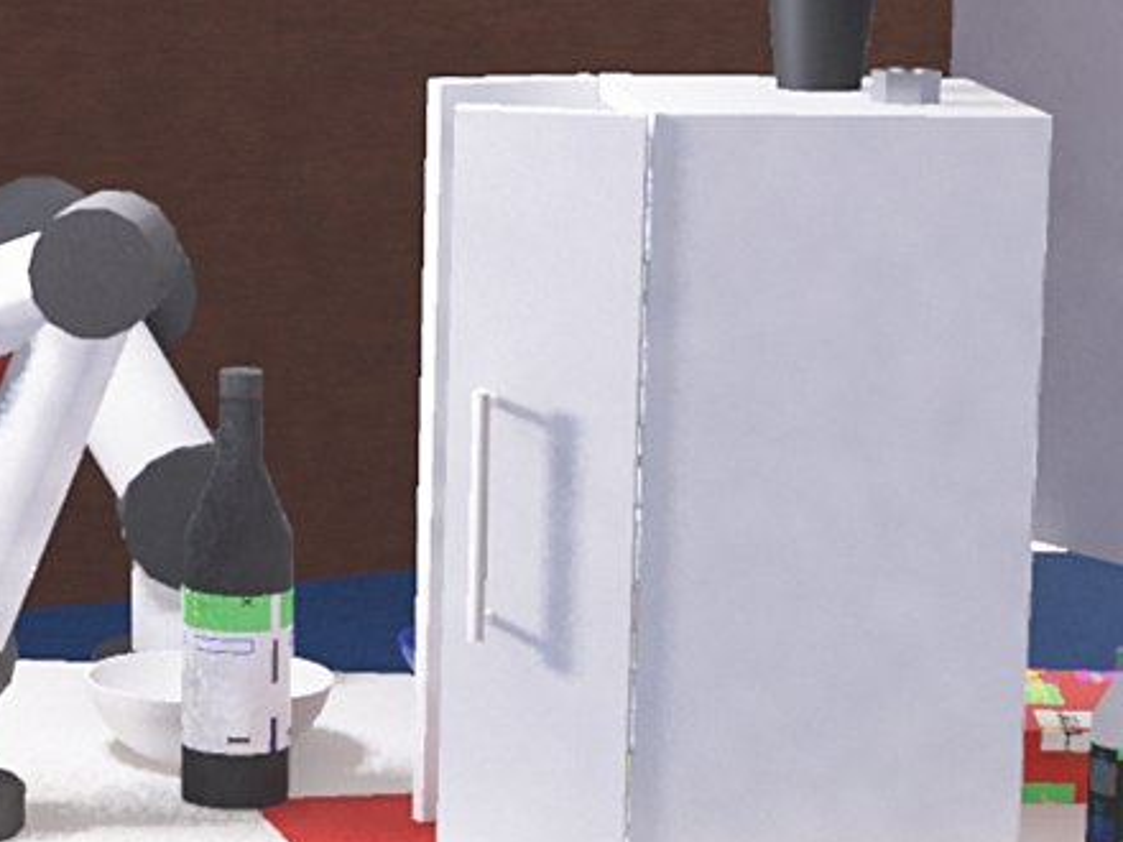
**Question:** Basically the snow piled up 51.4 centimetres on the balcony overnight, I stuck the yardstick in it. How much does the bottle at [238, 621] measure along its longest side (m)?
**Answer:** 0.31 meters

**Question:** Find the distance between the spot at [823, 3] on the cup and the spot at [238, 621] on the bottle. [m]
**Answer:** 0.58 meters

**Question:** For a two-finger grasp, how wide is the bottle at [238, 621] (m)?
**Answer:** 0.07 meters

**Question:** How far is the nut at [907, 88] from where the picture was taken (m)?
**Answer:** 2.99 meters

